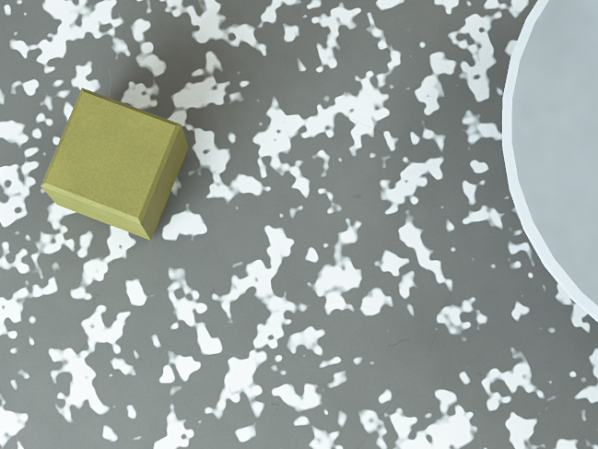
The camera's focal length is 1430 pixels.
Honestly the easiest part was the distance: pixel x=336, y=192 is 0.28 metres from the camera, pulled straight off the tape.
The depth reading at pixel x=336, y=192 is 0.28 metres.
